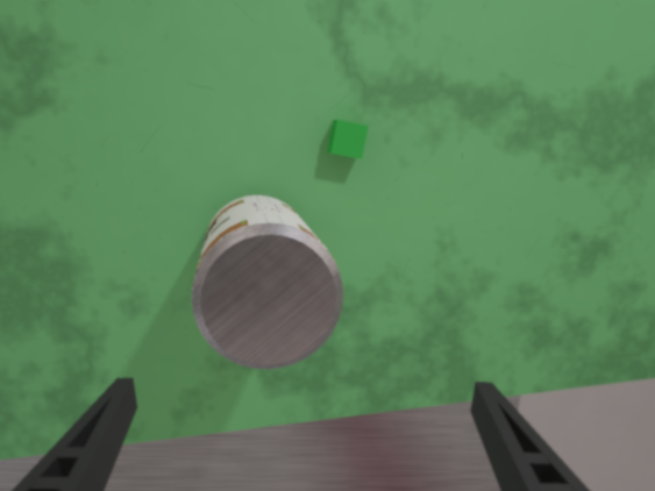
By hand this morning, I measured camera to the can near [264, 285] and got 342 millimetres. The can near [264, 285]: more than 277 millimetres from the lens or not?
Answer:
Yes
